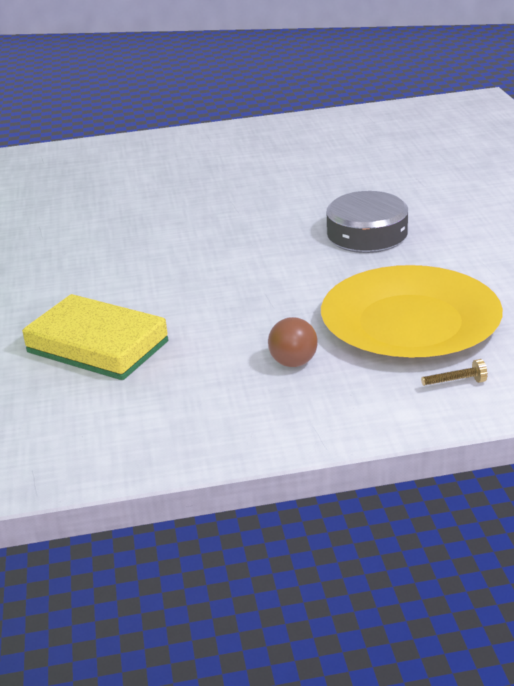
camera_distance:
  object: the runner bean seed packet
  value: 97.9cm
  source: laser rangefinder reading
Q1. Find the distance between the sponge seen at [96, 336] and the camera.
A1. approximately 88.1cm

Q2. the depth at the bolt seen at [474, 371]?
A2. approximately 82.3cm

